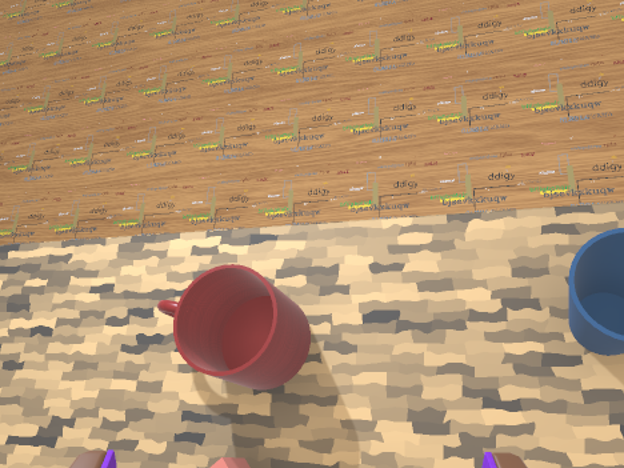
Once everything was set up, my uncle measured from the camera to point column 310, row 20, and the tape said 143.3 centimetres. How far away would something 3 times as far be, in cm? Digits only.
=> 429.9
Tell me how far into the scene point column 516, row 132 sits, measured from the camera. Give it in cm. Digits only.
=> 116
